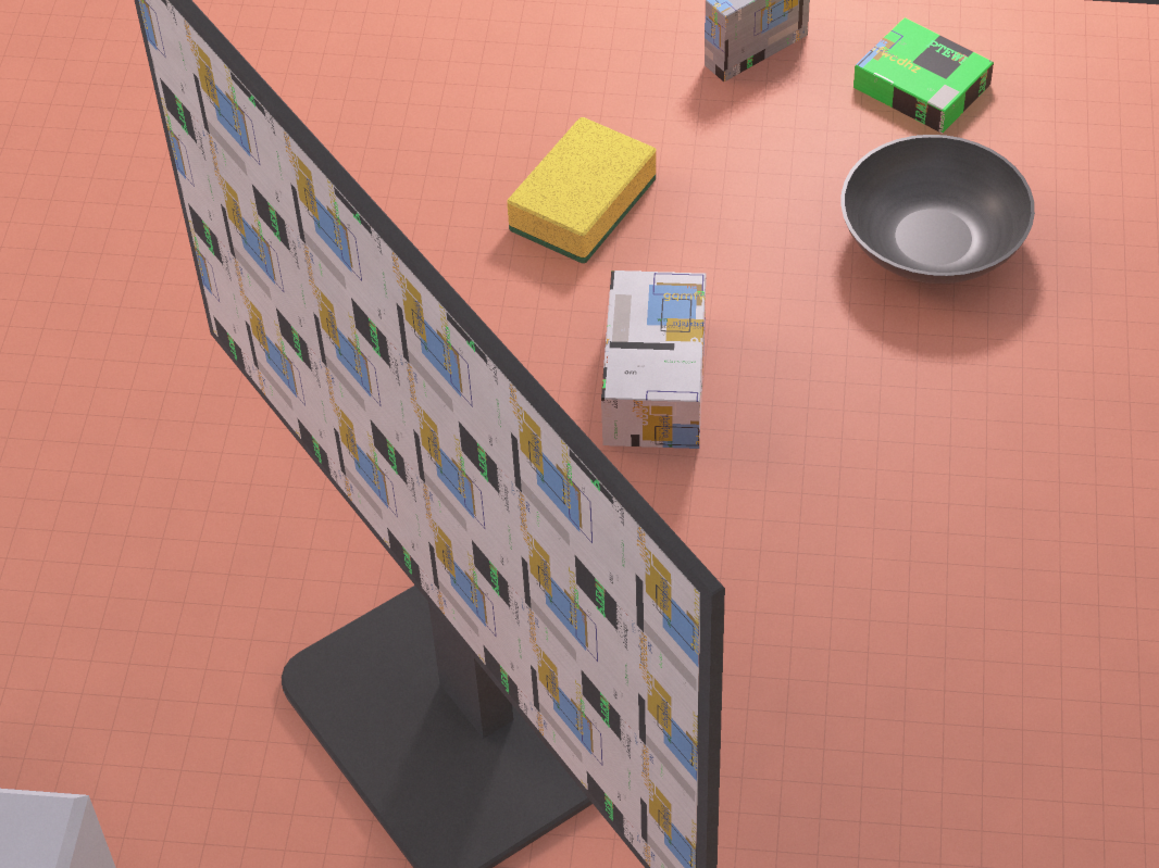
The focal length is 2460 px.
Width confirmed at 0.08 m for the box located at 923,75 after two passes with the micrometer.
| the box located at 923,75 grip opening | 0.08 m. |
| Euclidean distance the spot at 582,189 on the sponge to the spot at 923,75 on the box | 0.26 m. |
